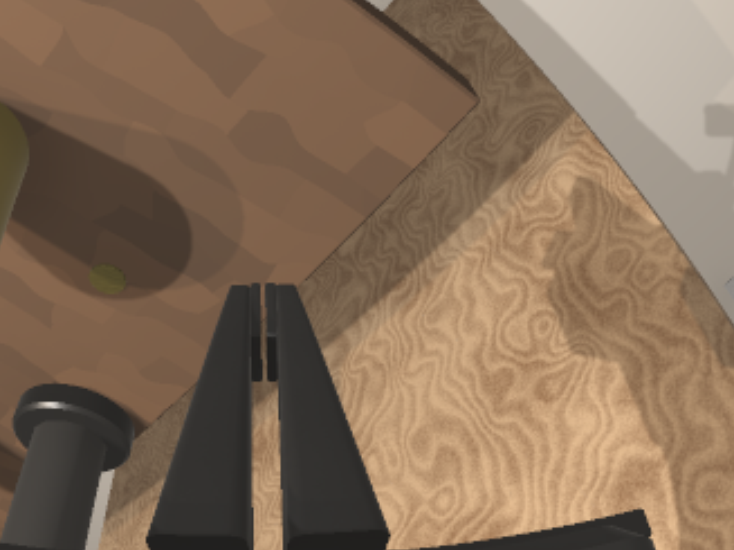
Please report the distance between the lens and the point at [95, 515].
224.8cm.
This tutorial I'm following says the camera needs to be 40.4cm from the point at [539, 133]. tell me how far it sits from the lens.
60.8cm.
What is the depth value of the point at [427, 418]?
55.5cm.
